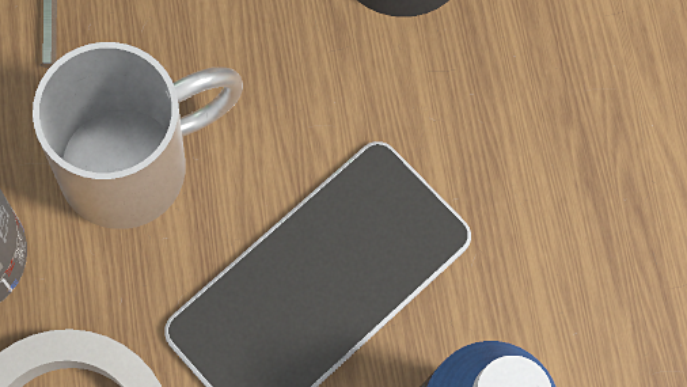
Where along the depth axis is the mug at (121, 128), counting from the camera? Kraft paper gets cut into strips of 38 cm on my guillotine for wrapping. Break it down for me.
True size ≈ 8.0 cm
Edge pixels: (47, 73), (183, 159)
Size in the image = √((183 − 47)² + (159 − 73)²) = 161 px
Focal length ≈ 1350 px
Depth = focal length × true size / size in the image = 1350 × 8.0 / 161 = 67.1 cm
